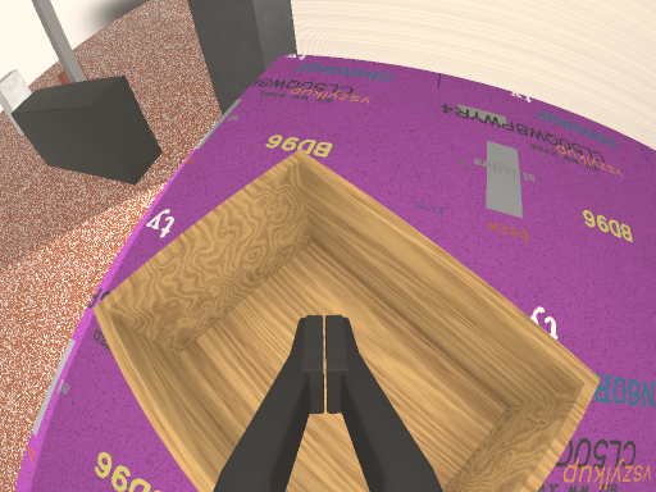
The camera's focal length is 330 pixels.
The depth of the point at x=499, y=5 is 34.3 cm.
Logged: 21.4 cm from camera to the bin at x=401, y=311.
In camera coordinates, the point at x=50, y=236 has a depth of 109 cm.
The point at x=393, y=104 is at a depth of 36.4 cm.
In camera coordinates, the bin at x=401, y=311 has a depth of 21.4 cm.
